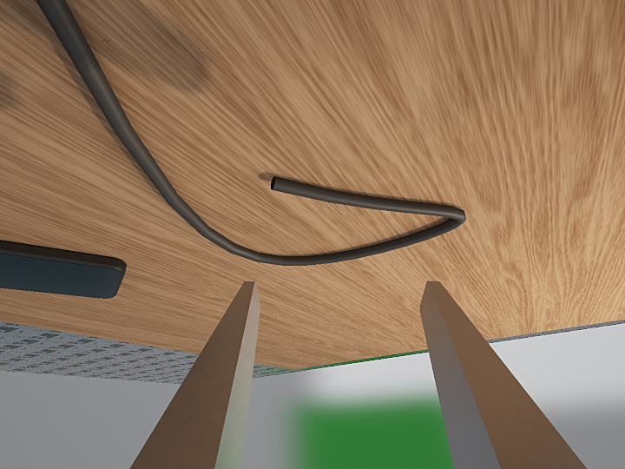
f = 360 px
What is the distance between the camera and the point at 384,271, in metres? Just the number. 0.29
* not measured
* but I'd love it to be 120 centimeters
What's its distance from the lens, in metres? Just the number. 0.29
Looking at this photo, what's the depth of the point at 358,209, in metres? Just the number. 0.204
